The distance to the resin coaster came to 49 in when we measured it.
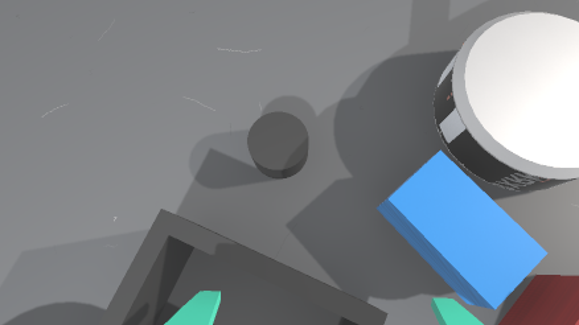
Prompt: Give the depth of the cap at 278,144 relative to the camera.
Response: 7.2 in.

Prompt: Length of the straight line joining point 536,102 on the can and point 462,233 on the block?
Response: 2.7 in.

